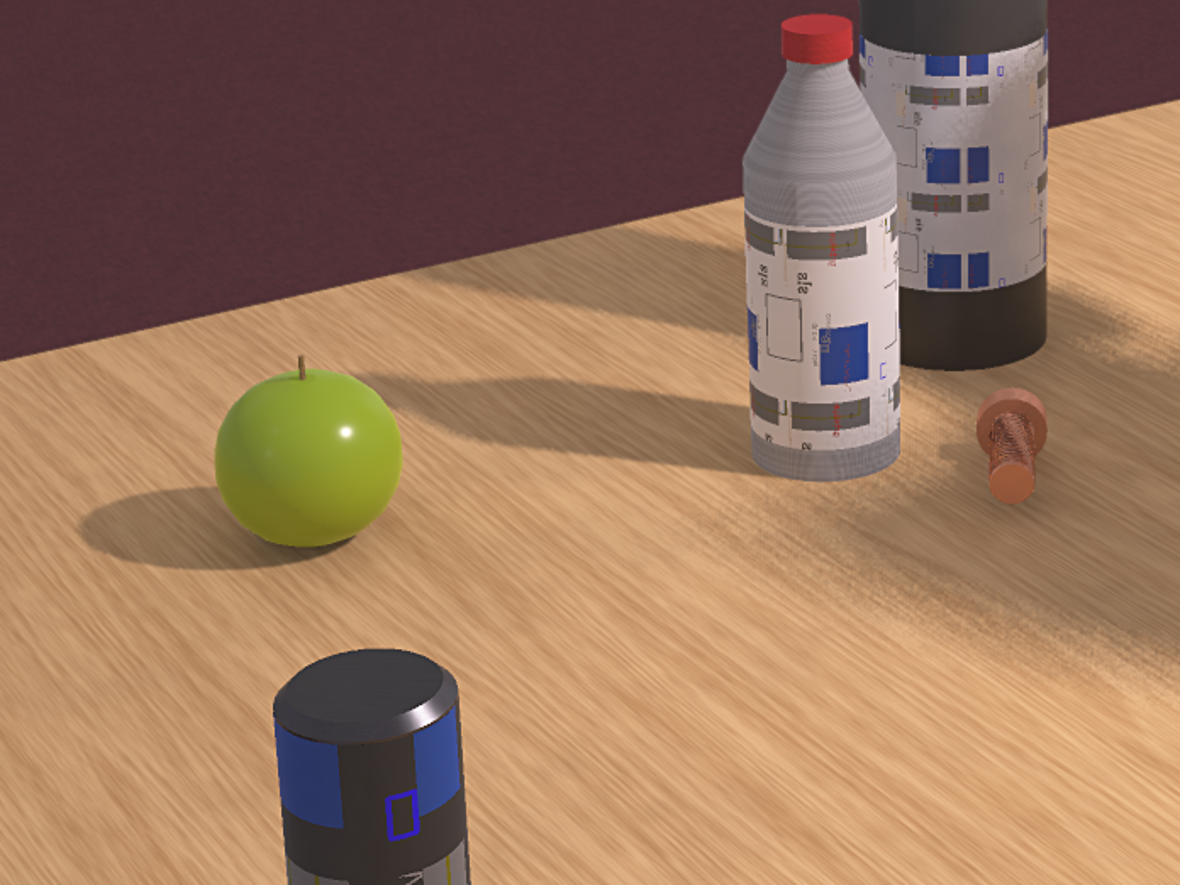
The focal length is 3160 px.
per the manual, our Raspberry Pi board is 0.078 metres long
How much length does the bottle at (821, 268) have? 0.2 metres
